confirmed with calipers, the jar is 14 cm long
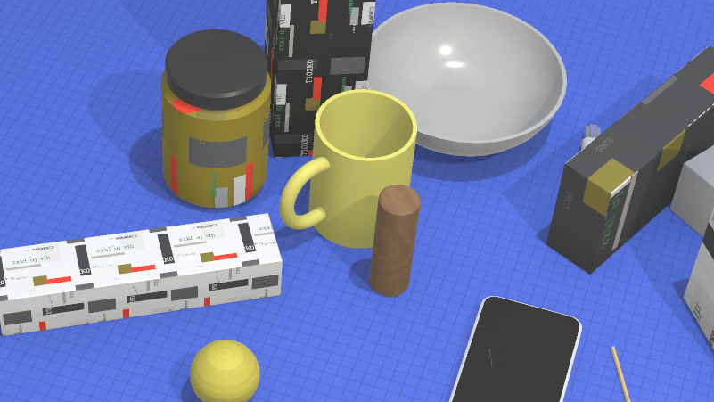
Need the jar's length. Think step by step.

Actual size ≈ 14.0 cm (as stated)
So the length is 14.0 cm.
